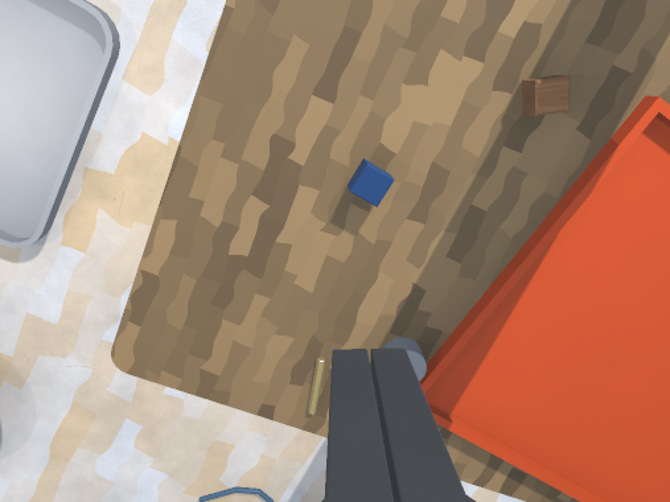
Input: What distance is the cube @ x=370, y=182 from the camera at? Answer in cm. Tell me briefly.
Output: Approximately 31 centimetres.
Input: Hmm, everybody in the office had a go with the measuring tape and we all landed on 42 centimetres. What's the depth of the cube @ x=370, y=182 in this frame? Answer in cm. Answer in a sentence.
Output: No need to estimate: it's 42 centimetres.
